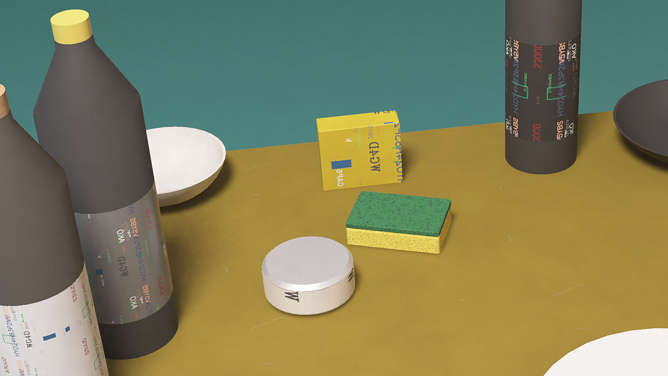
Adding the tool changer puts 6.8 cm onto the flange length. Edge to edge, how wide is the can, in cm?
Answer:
That'd be about 8 cm.
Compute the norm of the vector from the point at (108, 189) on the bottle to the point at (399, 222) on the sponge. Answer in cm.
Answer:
32 cm or so.
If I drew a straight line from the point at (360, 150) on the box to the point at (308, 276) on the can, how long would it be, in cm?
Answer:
Around 21 cm.
